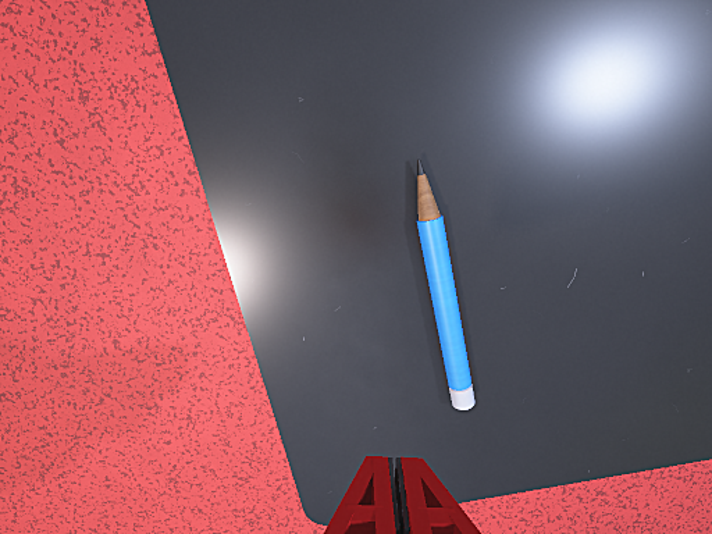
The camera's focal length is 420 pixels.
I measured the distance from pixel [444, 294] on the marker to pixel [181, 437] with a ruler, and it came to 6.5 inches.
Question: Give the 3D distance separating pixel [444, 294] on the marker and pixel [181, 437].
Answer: Straight line: 6.5 inches.

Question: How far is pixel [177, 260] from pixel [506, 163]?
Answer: 6.4 inches

